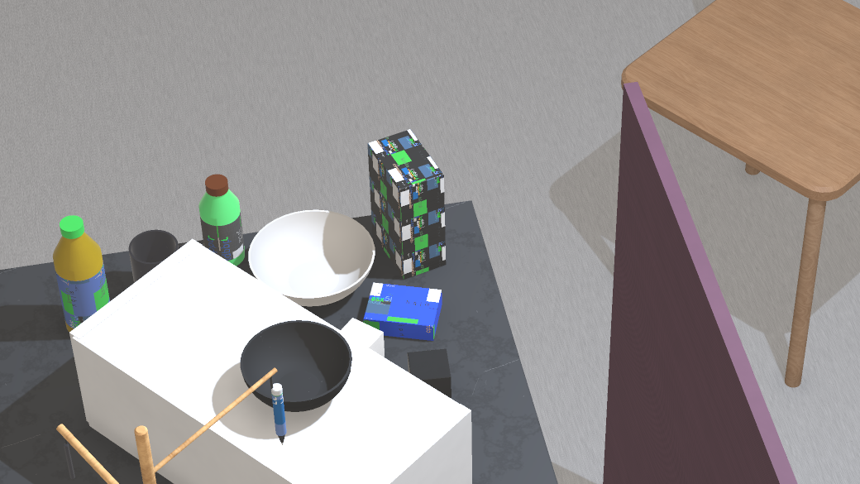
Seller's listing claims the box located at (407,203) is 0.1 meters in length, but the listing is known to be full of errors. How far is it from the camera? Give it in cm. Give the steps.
Real span ~ 19.4 cm
Edge pixels: (404, 132), (411, 276)
Span in pixels = sqrt((411 - 404)**2 + (276 - 132)**2) = 144 px
Focal length ~ 2310 px
Distance = focal length * real span / span in pixels = 2310 * 19.4 / 144 = 311.2 cm
